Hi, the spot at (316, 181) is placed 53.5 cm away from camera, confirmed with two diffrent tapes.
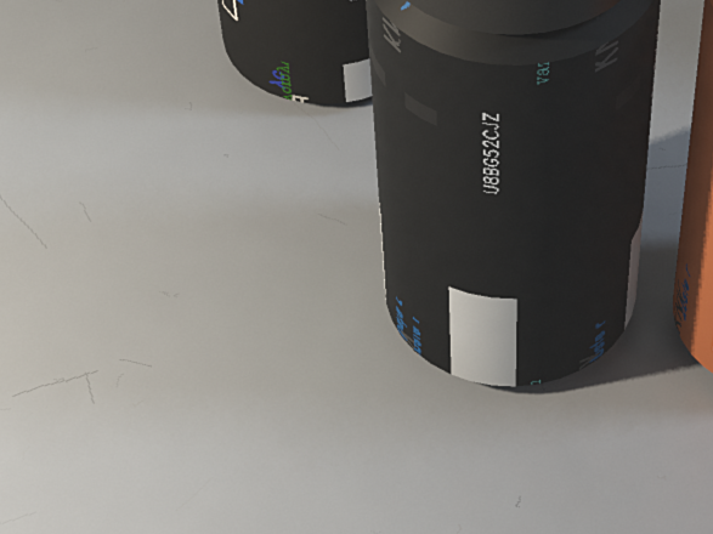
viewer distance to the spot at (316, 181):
53.5 cm.
